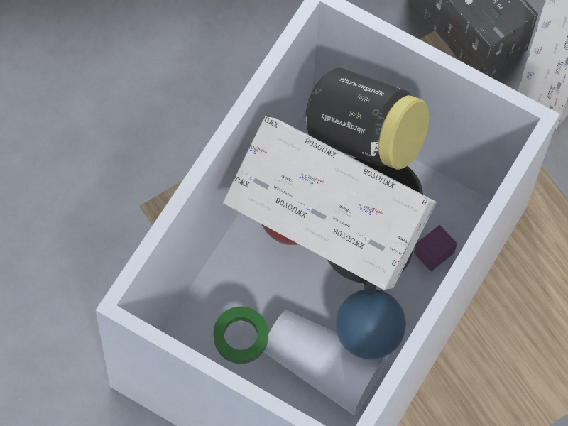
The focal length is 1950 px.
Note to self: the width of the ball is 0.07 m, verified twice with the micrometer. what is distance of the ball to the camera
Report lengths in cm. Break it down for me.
Actual size = 7.0 cm (given)
Endpoints: (335, 324), (405, 324)
Apparent size = 405 - 335 = 70 px
Depth = focal length × actual size / apparent size = 1950 × 7.0 / 70 = 195.0 cm
